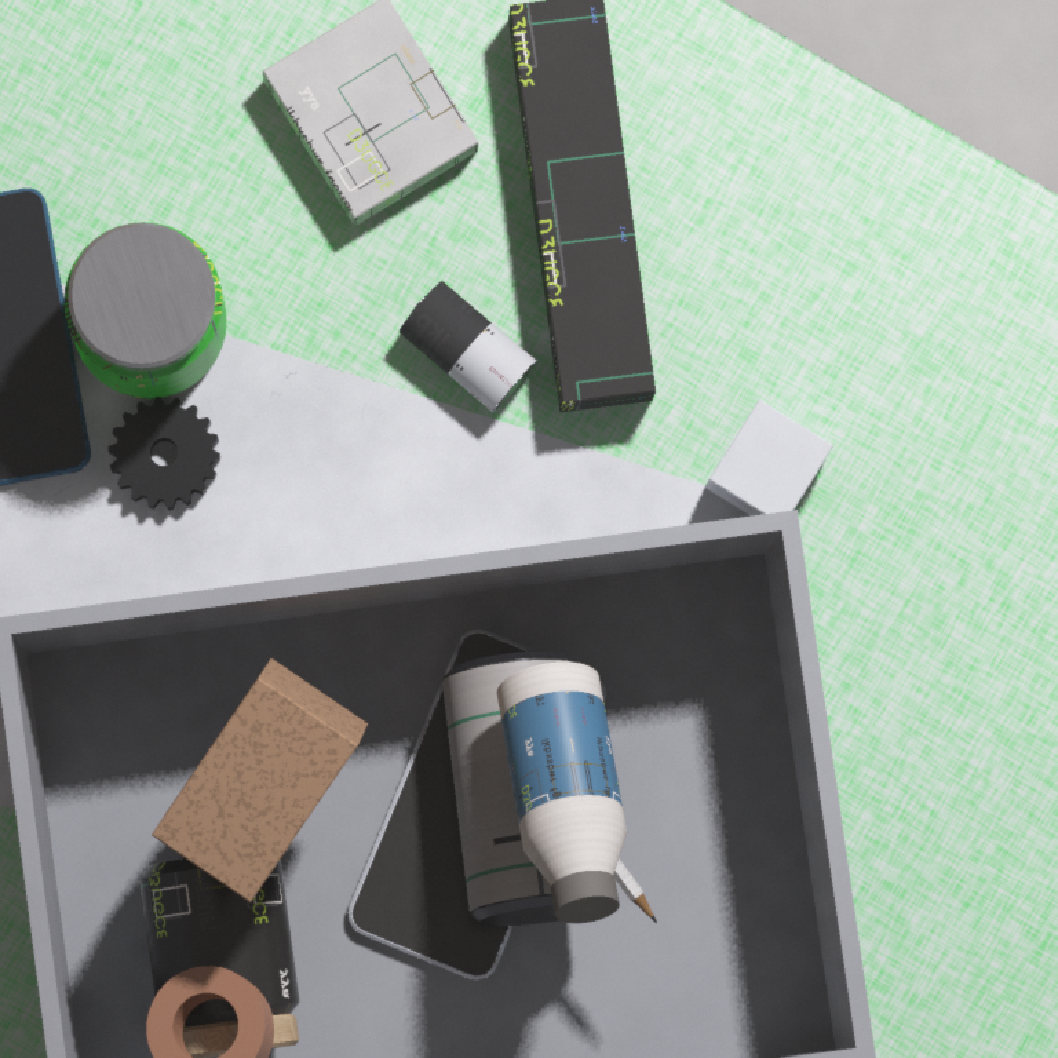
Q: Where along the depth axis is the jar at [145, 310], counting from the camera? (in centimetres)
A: It's about 265 cm away.
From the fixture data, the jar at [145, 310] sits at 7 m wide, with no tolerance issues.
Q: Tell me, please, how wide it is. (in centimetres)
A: That 7 m doesn't fit this picture. I'd estimate 7 cm.
